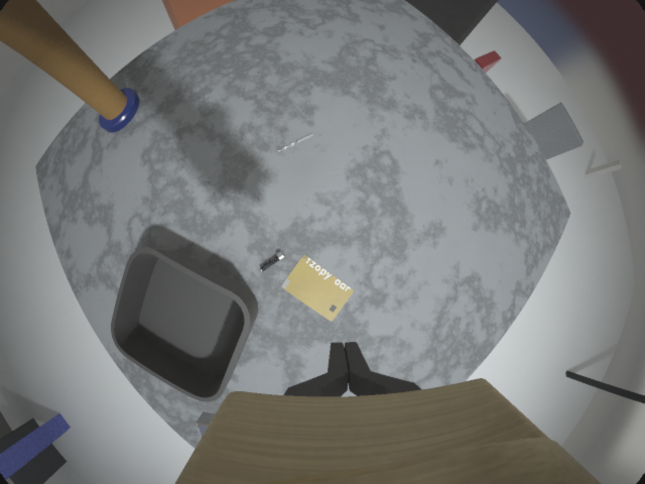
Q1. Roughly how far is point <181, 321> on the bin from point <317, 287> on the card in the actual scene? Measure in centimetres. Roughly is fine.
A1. 20 cm.

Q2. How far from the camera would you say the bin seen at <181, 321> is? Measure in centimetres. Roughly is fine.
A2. 30 cm.

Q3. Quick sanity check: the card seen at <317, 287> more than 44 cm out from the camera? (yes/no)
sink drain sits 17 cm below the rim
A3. No.

